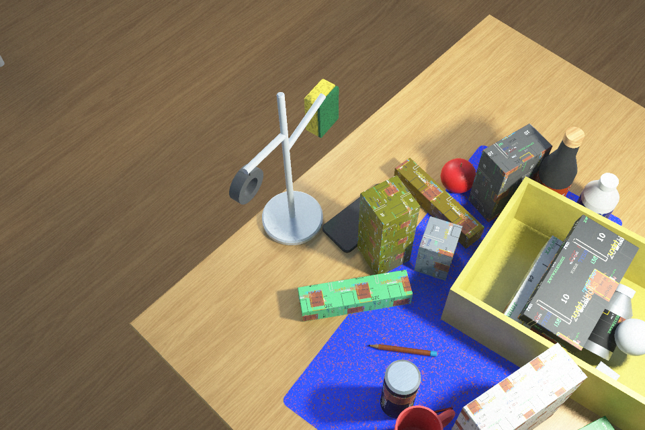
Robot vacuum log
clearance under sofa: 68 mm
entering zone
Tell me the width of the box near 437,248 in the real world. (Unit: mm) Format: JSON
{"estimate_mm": 57}
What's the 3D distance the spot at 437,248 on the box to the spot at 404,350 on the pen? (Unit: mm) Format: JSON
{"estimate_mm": 179}
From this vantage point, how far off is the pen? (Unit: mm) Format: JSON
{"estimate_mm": 1209}
